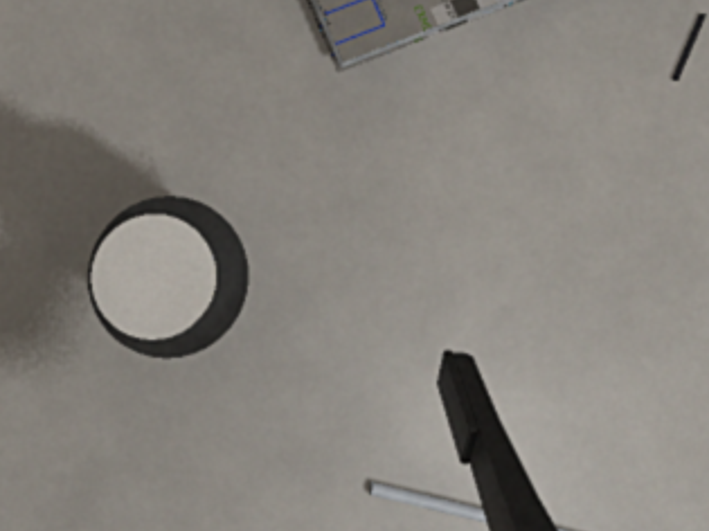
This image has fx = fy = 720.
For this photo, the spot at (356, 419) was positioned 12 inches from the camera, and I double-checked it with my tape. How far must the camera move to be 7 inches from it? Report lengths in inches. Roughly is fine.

5 inches

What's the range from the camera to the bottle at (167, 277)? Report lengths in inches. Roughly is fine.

6 inches

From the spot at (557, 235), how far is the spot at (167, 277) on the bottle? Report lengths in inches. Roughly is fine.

8 inches

